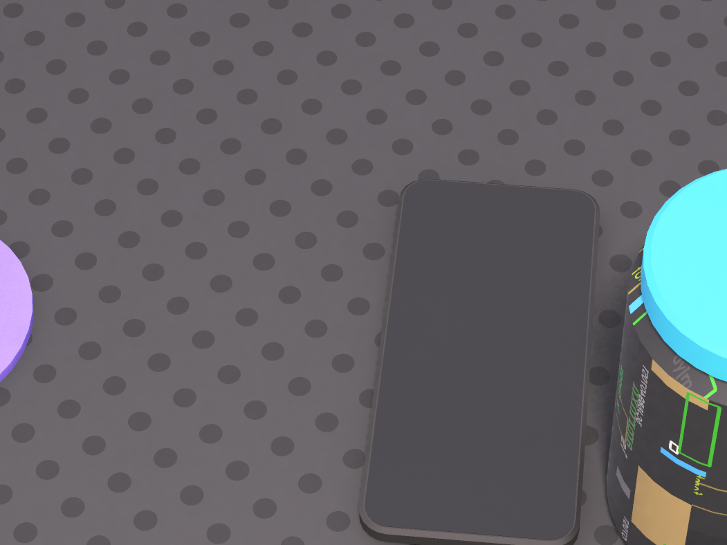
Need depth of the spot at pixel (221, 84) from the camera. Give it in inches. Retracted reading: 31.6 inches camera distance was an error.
36.5 inches
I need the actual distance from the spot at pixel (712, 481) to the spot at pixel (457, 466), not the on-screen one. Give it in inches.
4.3 inches
